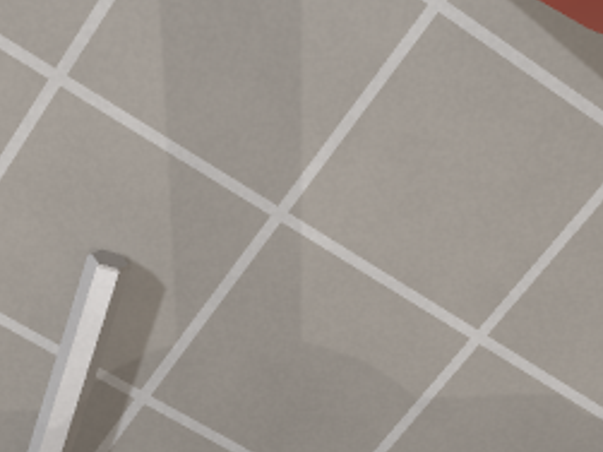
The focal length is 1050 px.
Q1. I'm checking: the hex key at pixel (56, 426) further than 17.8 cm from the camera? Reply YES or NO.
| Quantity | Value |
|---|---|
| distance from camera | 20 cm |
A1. YES

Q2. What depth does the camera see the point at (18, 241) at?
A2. 19.1 cm

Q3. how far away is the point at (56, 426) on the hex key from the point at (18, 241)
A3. 3.7 cm

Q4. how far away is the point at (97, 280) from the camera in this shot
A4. 18.8 cm

